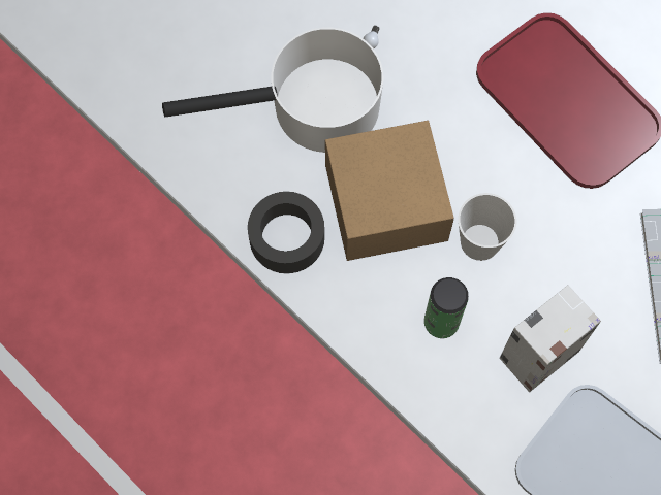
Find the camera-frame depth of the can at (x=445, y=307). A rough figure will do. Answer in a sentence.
It's about 6 feet away.

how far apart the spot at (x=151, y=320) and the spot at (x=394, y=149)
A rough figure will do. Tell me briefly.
Looks like 3 feet.

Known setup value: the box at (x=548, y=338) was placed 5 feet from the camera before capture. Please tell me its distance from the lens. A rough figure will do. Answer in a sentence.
That's 5 feet.

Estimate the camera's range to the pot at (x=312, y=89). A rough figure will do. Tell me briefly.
6 feet from the camera.

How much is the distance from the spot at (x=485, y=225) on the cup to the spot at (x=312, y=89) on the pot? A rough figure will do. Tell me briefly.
1 foot

